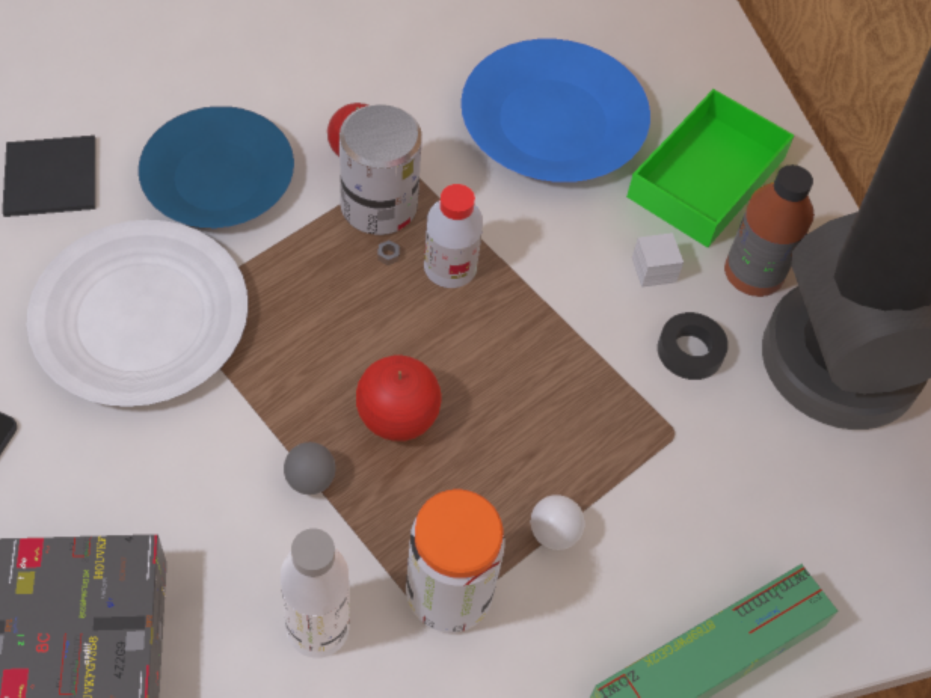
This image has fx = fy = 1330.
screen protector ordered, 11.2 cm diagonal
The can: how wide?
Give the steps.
Depth ≈ 118.9 cm
Edges: (340, 169), (418, 169)
Span in pixels = 418 − 340 = 78 px
Physical span = depth × span in pixels ÷ focal length = 118.9 × 78 ÷ 1330 = 7.0 cm
